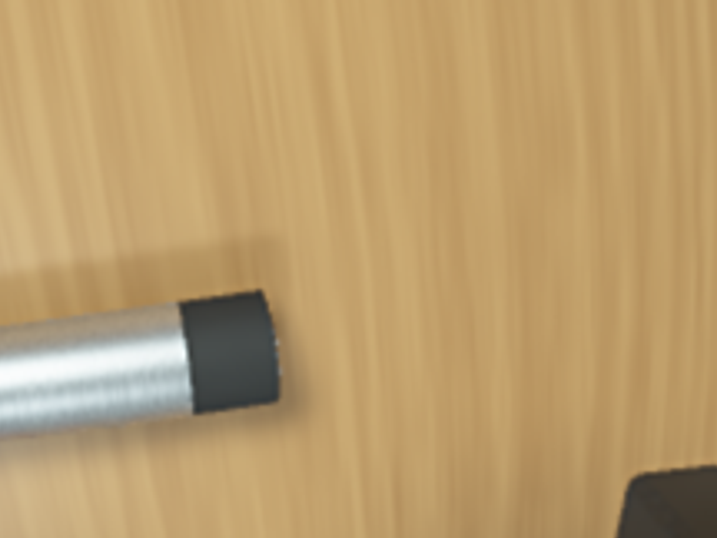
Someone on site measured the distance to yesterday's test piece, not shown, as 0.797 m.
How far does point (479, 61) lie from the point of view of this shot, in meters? 0.175 m
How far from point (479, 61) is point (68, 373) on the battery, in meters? 0.081 m
